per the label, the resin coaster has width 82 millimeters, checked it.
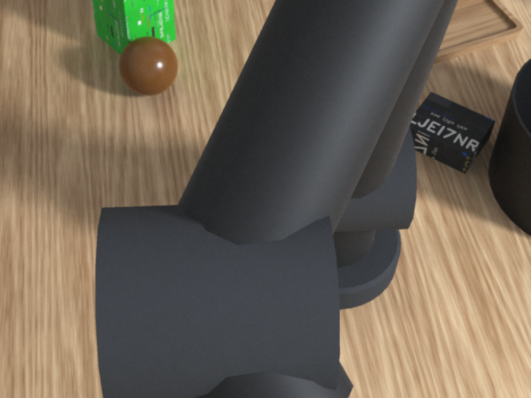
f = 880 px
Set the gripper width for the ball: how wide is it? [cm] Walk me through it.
Distance from the camera ≈ 98.1 cm
Opposite edges: (119, 66), (177, 66)
Apparent size = 177 − 119 = 58 px
Actual size = distance from the camera × apparent size ÷ focal length = 98.1 × 58 ÷ 880 = 6.5 cm
